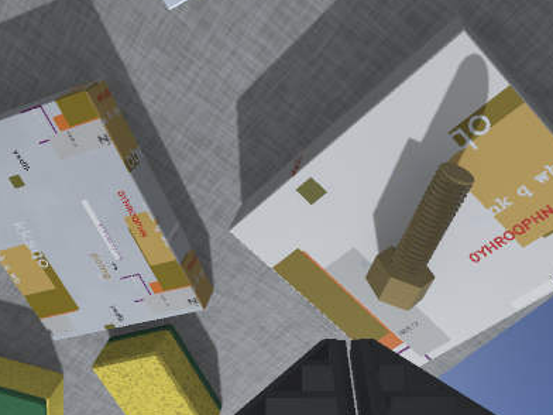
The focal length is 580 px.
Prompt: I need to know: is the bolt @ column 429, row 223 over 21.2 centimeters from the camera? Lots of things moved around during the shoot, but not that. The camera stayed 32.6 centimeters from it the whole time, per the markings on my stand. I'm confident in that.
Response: yes

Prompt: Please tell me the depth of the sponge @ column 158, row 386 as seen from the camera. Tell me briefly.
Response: It's 47.6 centimeters away.

